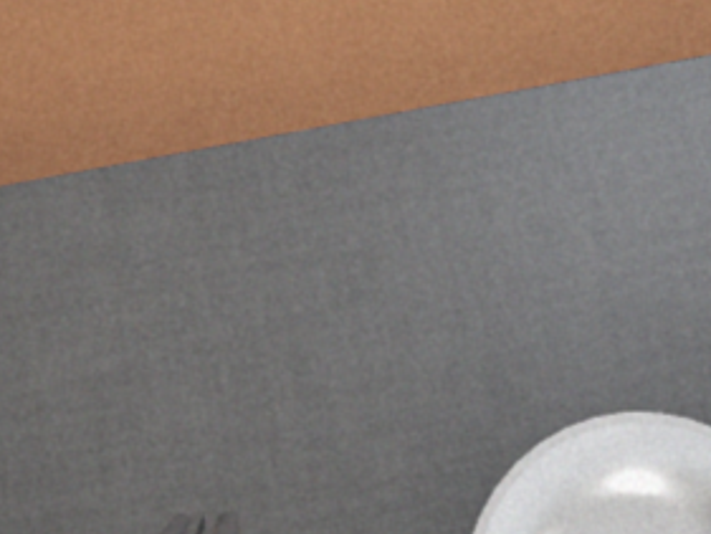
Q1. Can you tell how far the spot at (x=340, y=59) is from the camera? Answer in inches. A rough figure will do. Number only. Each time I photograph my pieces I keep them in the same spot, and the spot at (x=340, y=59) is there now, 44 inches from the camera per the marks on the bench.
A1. 44

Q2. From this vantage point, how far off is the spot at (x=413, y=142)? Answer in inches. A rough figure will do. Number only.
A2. 15

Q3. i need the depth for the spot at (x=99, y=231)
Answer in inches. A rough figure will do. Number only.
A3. 15

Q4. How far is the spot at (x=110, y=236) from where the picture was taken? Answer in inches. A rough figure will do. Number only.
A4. 15

